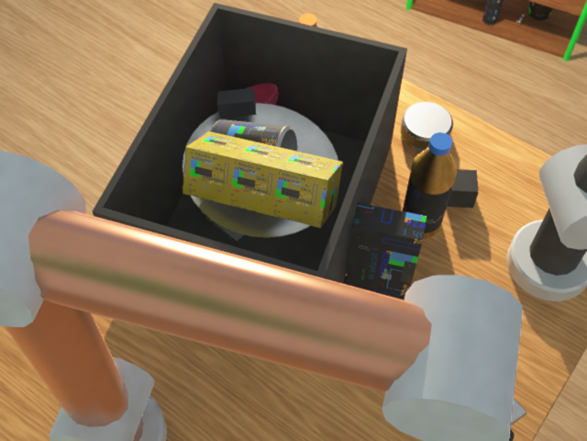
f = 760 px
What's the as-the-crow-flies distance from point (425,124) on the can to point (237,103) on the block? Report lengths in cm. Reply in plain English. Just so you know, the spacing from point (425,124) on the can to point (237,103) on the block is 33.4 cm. It comes to 33.4 centimetres.
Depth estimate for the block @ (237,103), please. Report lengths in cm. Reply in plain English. 111 centimetres.
